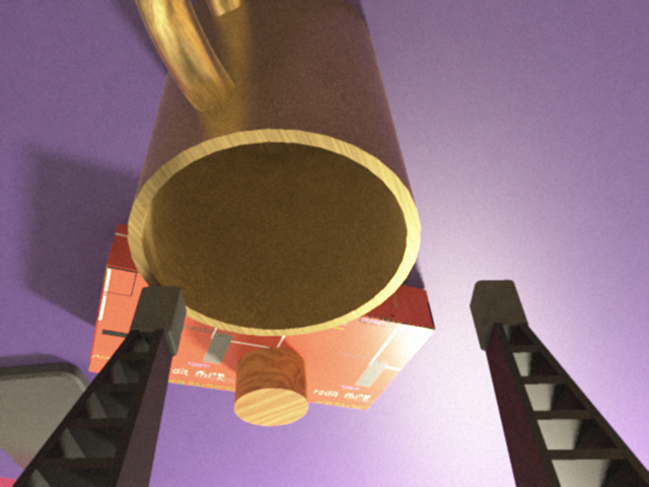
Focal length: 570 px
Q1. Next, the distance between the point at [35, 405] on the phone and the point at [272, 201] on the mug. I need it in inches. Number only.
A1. 8.7

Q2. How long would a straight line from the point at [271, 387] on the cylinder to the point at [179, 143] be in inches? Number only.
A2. 6.3

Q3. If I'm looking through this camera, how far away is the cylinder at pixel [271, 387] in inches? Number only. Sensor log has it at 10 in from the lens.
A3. 10

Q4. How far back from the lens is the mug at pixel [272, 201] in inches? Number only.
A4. 7.7

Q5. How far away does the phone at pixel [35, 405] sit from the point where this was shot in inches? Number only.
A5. 12.8

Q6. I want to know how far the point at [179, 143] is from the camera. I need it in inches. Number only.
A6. 4.6

